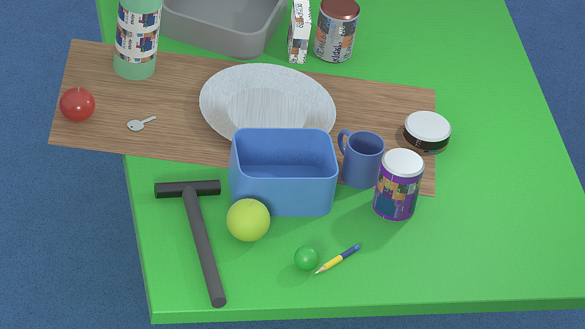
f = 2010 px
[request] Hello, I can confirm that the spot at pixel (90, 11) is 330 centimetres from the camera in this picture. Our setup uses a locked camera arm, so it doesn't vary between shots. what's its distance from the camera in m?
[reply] 3.3
